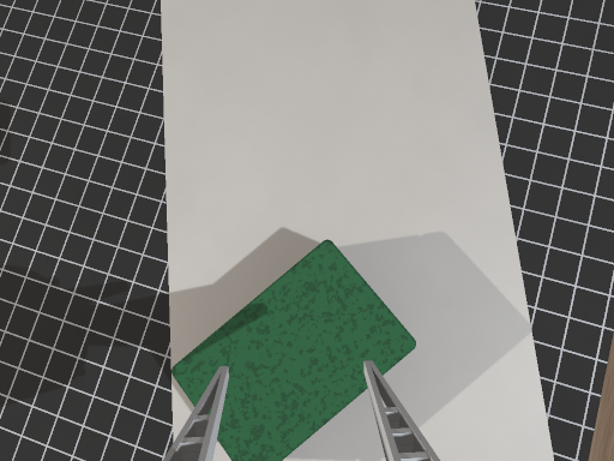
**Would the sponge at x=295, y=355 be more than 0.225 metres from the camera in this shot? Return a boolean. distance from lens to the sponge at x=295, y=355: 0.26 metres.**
true

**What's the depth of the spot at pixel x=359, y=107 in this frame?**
The depth is 0.329 metres.

